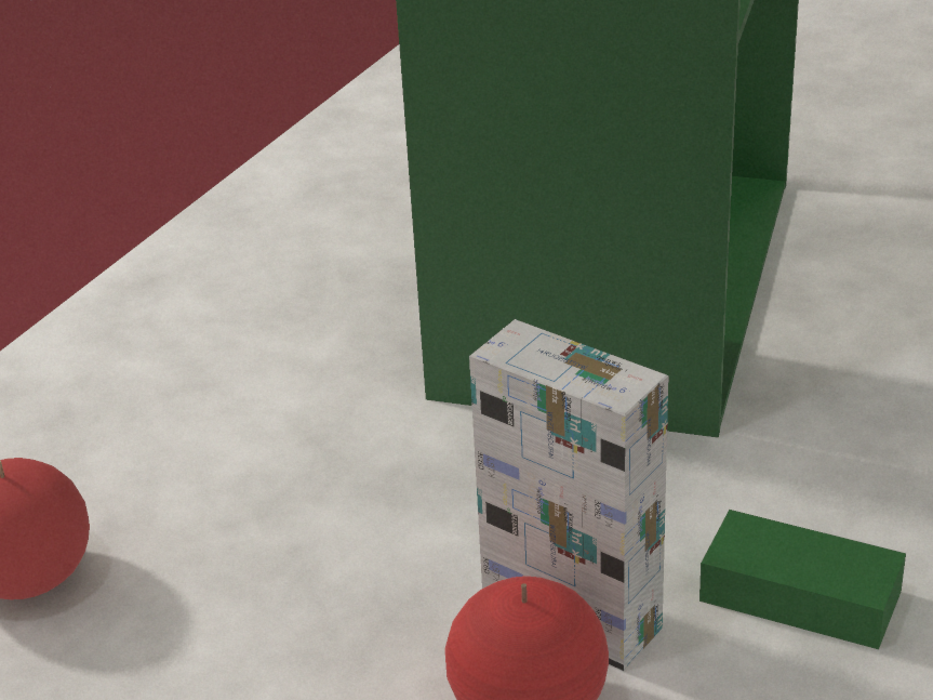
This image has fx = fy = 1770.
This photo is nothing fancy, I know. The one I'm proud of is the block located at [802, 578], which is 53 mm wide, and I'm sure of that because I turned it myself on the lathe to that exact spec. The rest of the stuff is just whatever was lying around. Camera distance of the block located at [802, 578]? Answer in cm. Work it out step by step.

Actual span = 5.3 cm (given)
Edges: (788, 624), (813, 530)
Apparent span = sqrt((813 - 788)**2 + (624 - 530)**2) = 97 px
Depth = focal length * actual span / apparent span = 1770 * 5.3 / 97 = 96.7 cm
